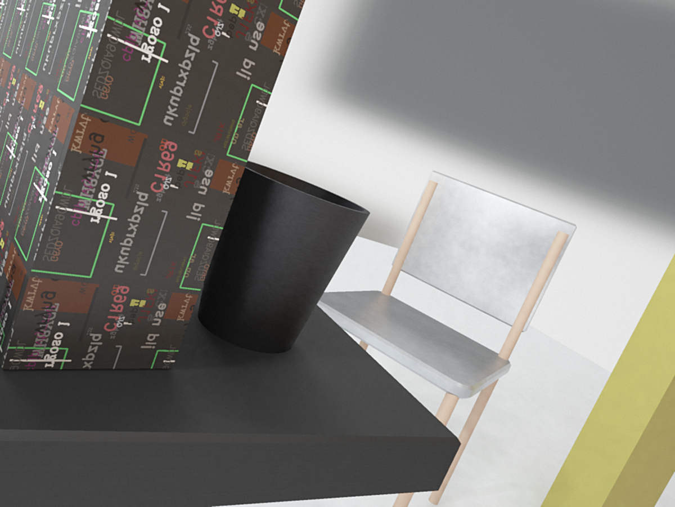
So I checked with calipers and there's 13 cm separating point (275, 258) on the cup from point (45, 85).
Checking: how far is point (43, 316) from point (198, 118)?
I get 9.6 cm.
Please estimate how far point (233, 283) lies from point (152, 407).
Straight line: 9.1 cm.
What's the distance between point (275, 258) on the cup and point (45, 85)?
13 cm, going by the figure you gave.
